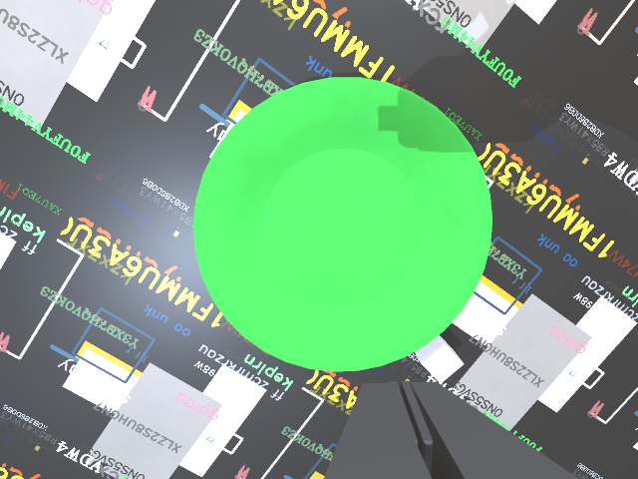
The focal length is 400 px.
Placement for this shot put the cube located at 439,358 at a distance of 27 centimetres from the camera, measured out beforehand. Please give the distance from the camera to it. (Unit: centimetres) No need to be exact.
27
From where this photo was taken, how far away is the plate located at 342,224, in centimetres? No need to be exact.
27
